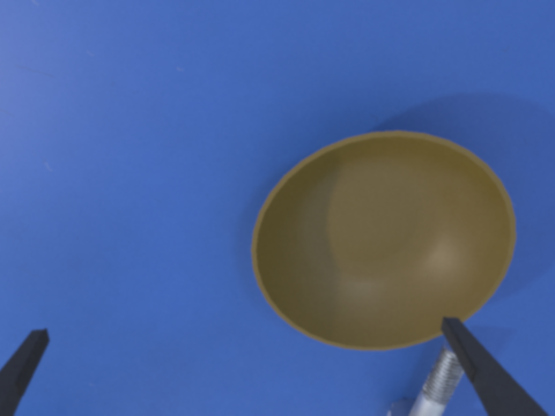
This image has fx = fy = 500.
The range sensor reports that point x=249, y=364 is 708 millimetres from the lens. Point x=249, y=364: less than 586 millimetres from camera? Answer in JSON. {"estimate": false}
